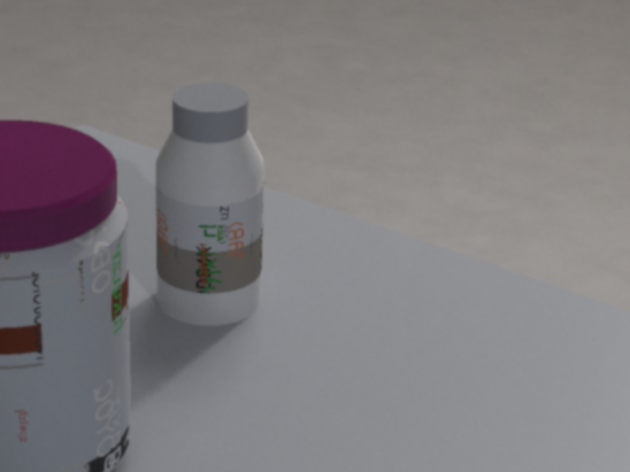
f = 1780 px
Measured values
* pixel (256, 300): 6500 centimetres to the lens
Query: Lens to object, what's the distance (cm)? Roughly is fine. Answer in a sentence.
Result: I think there's been a mix-up: it looks like 73 centimetres, not 6500 centimetres.
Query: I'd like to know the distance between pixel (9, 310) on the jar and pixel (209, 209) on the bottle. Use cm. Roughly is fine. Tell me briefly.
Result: Straight line: 15 centimetres.
